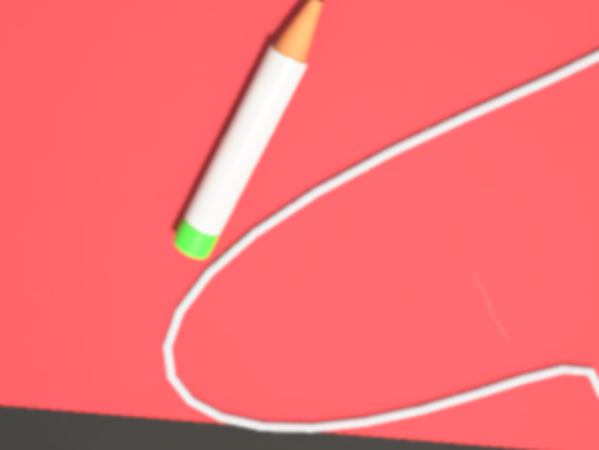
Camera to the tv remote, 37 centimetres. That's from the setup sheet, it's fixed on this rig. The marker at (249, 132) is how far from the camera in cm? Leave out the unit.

41.9

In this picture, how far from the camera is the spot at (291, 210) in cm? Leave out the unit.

44.2

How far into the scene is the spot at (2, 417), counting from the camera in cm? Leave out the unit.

47.7

